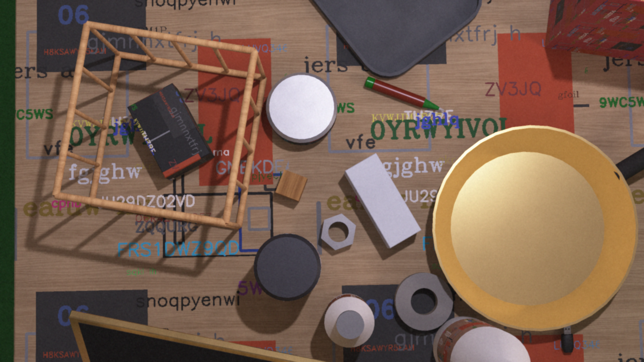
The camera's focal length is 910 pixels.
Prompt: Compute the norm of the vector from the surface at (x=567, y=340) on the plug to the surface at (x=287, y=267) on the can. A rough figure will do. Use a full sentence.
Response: The surface at (x=567, y=340) on the plug and the surface at (x=287, y=267) on the can are 36 centimeters apart.

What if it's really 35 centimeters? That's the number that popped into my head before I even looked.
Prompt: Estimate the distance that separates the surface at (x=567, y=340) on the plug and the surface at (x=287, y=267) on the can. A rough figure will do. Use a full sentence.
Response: From the surface at (x=567, y=340) on the plug to the surface at (x=287, y=267) on the can it is 36 centimeters.

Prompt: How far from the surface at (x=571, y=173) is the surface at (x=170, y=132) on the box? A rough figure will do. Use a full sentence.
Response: The Euclidean distance from the surface at (x=170, y=132) on the box to the surface at (x=571, y=173) measures 48 centimeters.

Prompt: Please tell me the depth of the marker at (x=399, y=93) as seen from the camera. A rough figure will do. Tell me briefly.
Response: The depth at the marker at (x=399, y=93) is 111 centimeters.

